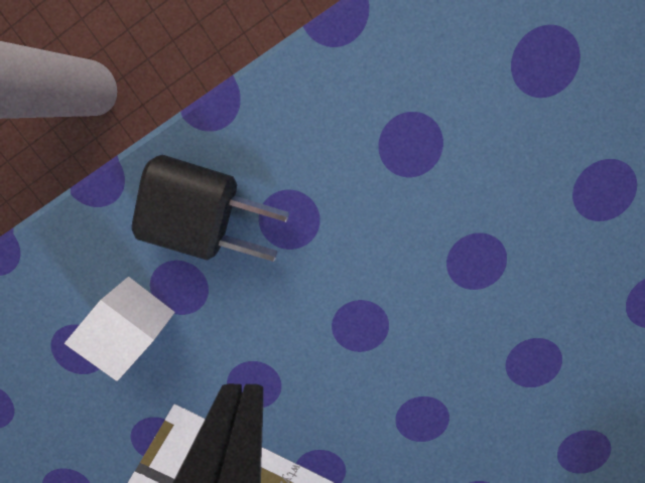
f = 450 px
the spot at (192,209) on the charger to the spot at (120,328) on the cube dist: 1.7 in
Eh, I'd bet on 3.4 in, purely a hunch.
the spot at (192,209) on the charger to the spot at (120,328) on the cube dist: 1.7 in
